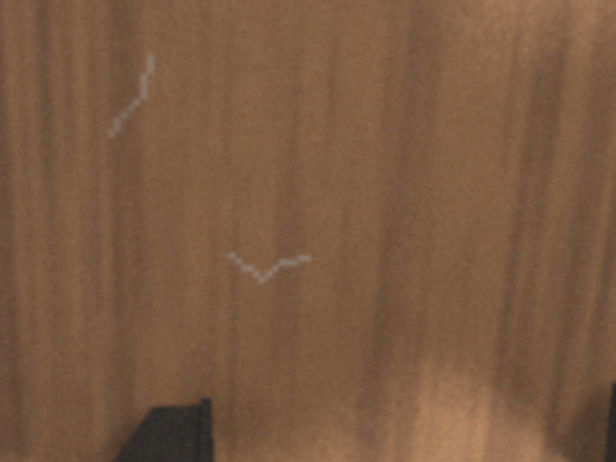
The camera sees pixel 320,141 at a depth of 10.7 centimeters.
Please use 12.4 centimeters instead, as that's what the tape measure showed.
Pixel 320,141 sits 12.4 centimeters from the camera.
